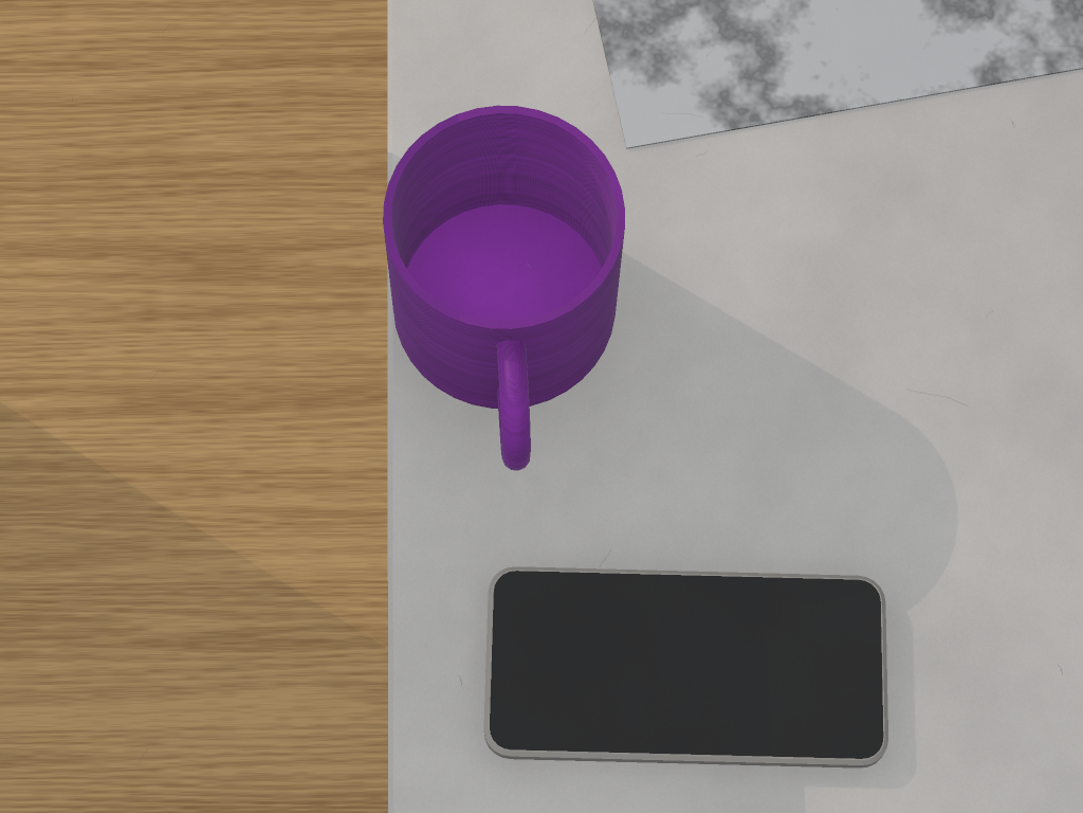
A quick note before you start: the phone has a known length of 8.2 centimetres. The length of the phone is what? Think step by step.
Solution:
Real size ≈ 8.2 cm (given)
So the length is 8.2 cm.
